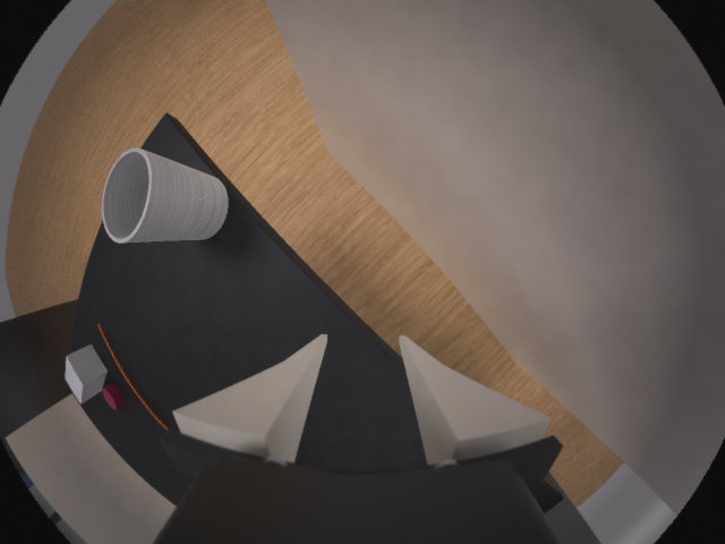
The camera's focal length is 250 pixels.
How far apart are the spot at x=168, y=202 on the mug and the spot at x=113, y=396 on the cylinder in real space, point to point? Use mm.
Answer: 407 millimetres
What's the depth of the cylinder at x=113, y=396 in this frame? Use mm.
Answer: 231 millimetres
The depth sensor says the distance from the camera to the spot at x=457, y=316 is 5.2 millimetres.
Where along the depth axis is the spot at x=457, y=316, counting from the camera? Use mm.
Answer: That 5.2 millimetres doesn't fit this picture. I'd estimate 890 millimetres.
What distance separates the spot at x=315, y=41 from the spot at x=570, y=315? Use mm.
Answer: 470 millimetres
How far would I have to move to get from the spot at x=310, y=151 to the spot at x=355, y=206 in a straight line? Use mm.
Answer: 267 millimetres
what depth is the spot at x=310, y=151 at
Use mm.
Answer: 813 millimetres
